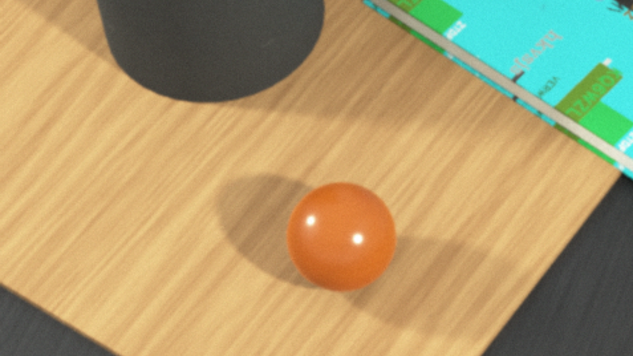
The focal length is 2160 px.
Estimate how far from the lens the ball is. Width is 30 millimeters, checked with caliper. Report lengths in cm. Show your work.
True span: about 3.0 cm (given)
Opposite edges: (287, 237), (396, 237)
Span in pixels = 396 - 287 = 109 px
Depth = focal length * true span / span in pixels = 2160 * 3.0 / 109 = 59.4 cm
